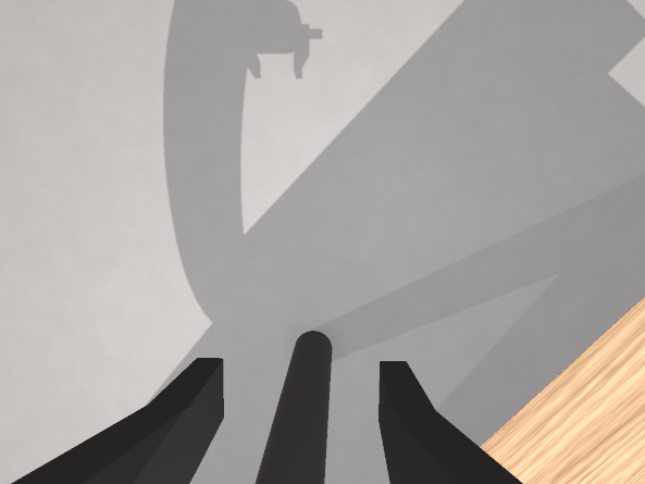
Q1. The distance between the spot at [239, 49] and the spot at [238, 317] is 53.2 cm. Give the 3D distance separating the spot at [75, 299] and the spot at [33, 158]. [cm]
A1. 29.8

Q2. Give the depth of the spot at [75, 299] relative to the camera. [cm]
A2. 92.2

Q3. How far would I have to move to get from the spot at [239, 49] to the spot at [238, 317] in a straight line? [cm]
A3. 53.2

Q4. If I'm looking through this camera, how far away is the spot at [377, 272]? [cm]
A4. 88.7

